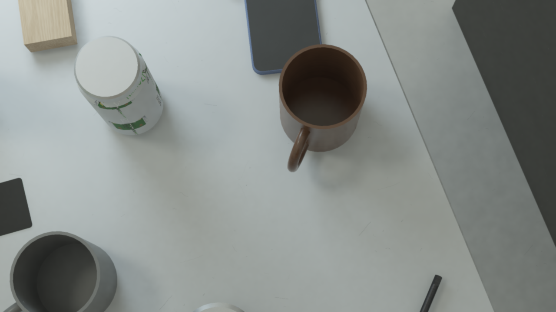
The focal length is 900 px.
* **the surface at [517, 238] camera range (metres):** 1.754
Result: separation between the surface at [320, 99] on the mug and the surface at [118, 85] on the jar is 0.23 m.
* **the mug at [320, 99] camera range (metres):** 0.936
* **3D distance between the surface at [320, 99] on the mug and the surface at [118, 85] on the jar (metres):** 0.23
